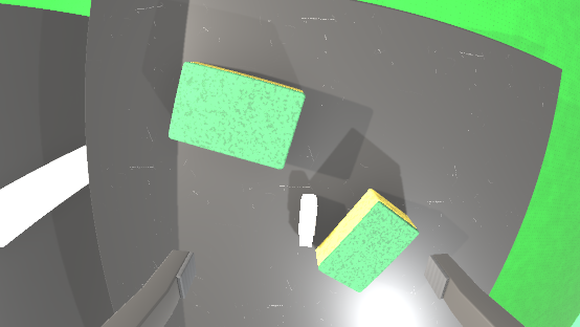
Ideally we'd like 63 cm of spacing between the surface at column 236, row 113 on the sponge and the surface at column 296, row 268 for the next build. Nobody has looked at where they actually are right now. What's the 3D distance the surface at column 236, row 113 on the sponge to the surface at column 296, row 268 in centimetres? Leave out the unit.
18.8
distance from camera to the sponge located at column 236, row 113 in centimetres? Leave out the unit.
24.9
